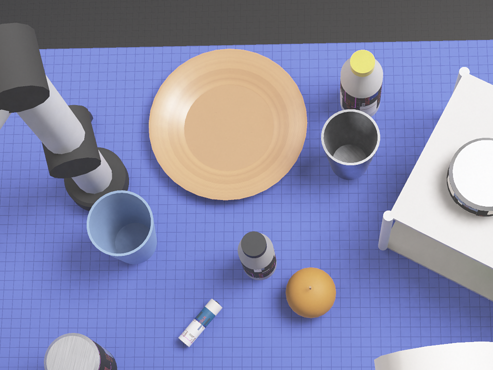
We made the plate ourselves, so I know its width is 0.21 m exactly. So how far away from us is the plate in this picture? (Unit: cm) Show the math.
Actual size ≈ 21.0 cm, as given
Edges: (172, 179), (283, 69)
Apparent size = √((283 - 172)² + (179 - 69)²) = 156 px
Focal length ≈ 1160 px
Distance from the camera = focal length × actual size / apparent size = 1160 × 21.0 / 156 = 156.2 cm
